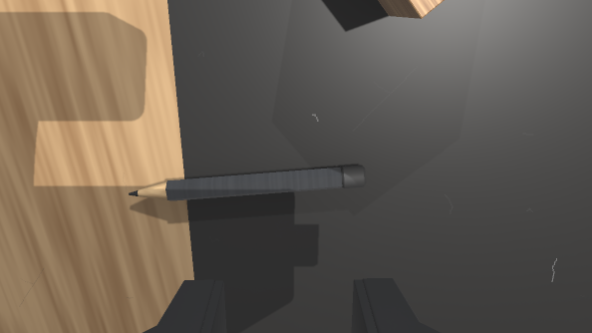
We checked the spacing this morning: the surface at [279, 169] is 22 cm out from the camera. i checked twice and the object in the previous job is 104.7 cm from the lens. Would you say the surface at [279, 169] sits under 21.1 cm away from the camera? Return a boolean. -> false
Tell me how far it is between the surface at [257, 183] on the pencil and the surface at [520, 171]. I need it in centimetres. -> about 12.4 cm
